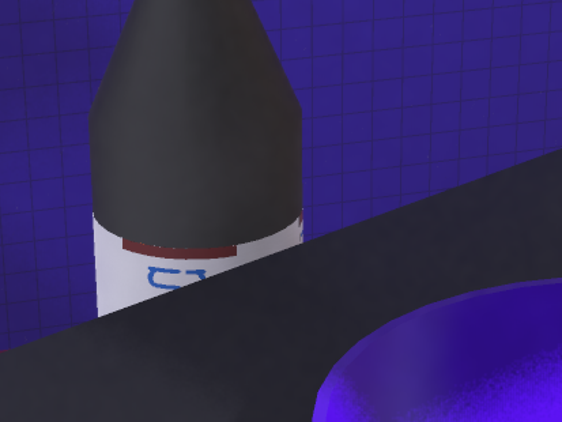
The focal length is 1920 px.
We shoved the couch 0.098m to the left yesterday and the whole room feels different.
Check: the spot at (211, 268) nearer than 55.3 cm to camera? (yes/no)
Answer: no
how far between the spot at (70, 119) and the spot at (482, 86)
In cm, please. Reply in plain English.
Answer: Measured in 3D, the distance from the spot at (70, 119) to the spot at (482, 86) is 67.1 cm.
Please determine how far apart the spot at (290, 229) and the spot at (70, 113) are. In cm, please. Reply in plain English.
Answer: The distance from the spot at (290, 229) to the spot at (70, 113) is 224.2 cm.
